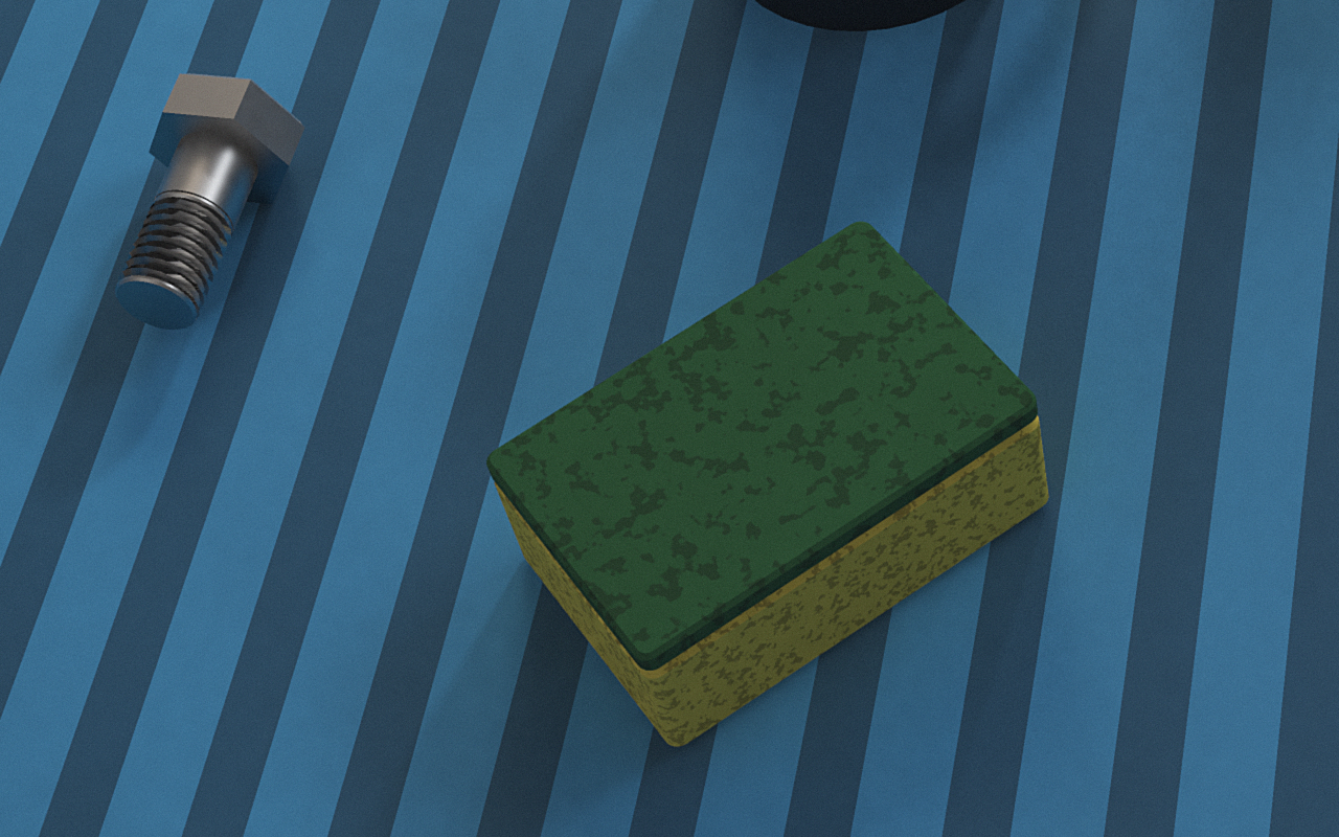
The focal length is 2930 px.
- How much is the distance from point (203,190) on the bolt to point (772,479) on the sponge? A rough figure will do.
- Around 17 centimetres.
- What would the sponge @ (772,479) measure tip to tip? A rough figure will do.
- Around 10 centimetres.
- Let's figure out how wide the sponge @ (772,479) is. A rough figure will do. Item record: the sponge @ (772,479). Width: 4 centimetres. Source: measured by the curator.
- 4 centimetres.
